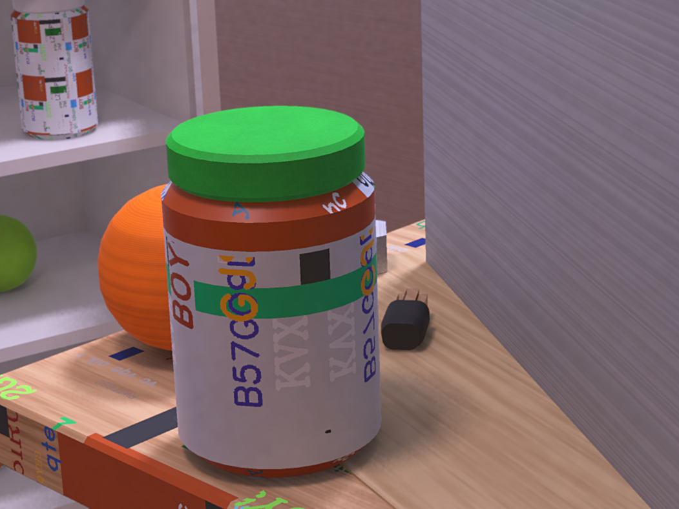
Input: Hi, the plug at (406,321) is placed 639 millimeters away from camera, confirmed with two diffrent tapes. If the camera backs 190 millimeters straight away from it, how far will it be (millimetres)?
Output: 829
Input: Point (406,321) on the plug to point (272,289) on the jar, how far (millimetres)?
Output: 130
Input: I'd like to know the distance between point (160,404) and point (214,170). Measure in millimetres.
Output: 126
